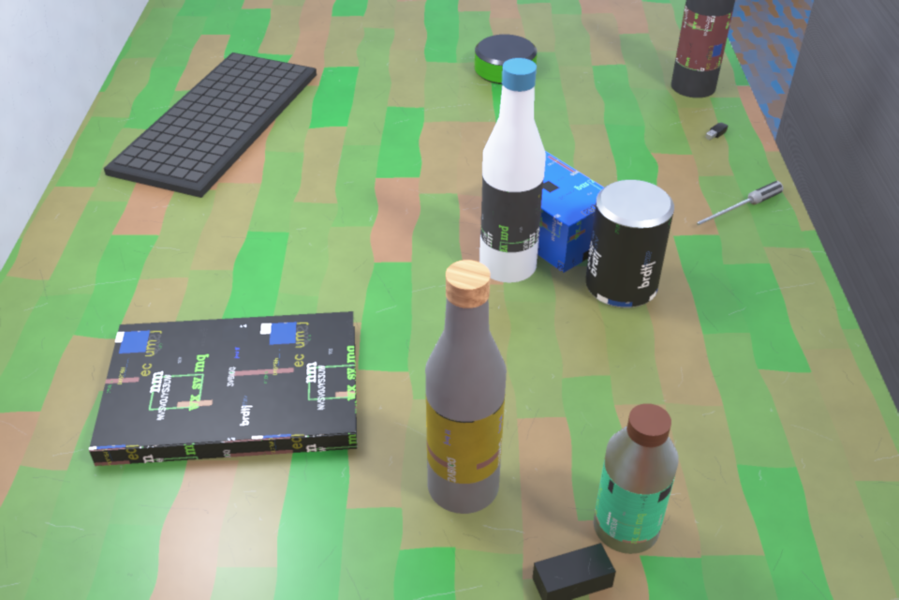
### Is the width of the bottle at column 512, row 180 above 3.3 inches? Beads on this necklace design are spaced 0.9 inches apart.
no

